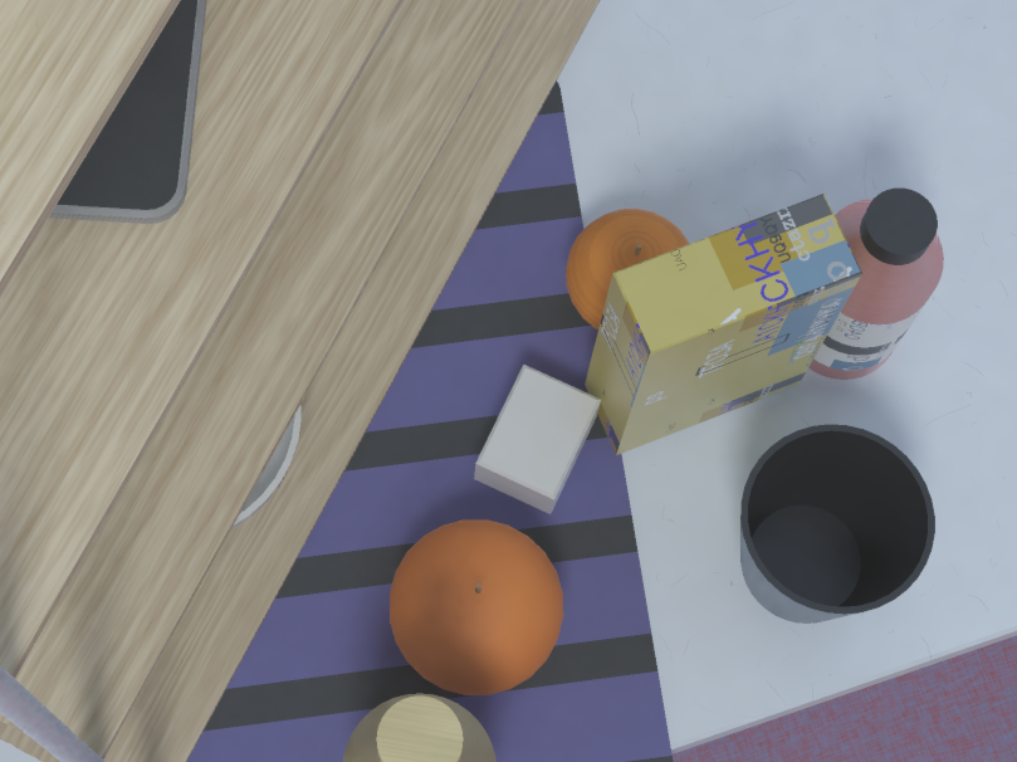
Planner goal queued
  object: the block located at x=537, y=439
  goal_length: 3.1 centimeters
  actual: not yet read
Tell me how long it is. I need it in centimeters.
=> 5.6 centimeters
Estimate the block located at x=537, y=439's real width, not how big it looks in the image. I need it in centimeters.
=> 3.9 centimeters
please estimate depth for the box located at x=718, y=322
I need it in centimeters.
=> 88.7 centimeters
